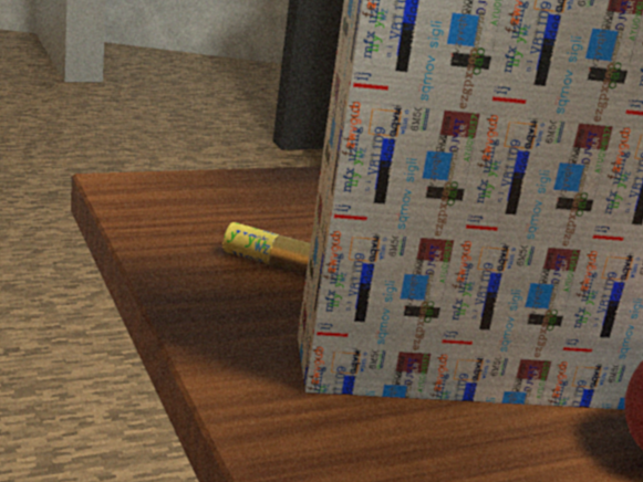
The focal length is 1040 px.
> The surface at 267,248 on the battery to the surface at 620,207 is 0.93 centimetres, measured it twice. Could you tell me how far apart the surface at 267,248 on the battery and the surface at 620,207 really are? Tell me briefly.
0.93 centimetres can't be right. It looks like about 21.5 centimetres.
